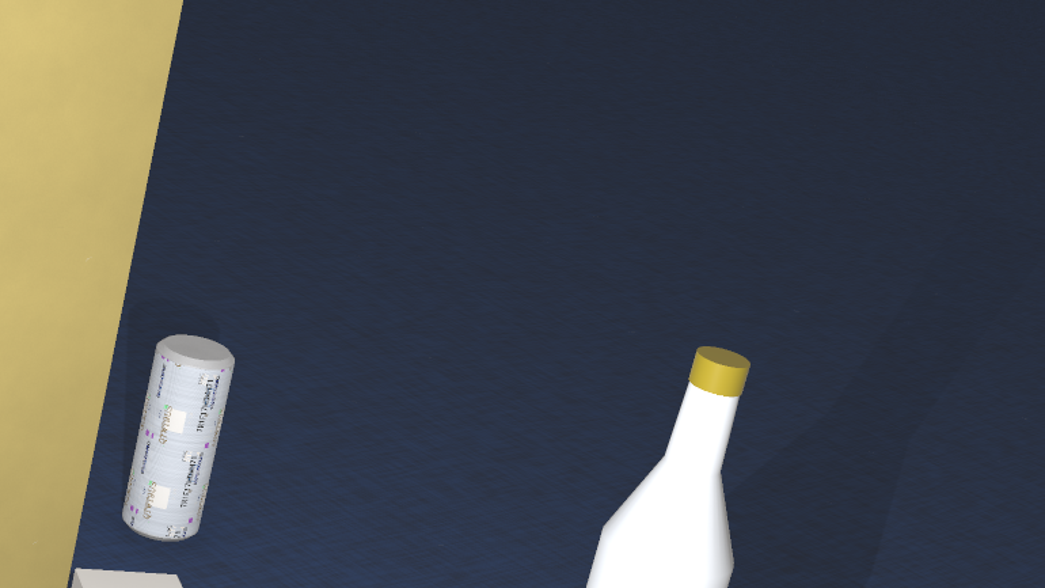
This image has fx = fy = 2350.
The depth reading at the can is 5.2 ft.
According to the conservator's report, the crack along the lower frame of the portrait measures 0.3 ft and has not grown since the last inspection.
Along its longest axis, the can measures 0.5 ft.
